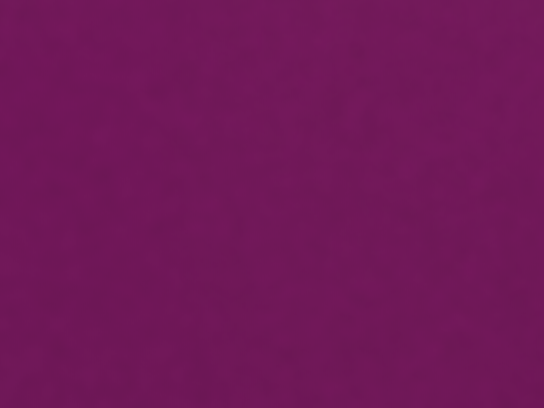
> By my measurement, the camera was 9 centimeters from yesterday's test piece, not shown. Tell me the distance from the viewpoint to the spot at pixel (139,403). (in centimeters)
It's about 31.7 cm away.
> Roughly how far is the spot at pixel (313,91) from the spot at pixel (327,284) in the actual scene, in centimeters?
Around 4.2 cm, point to point.
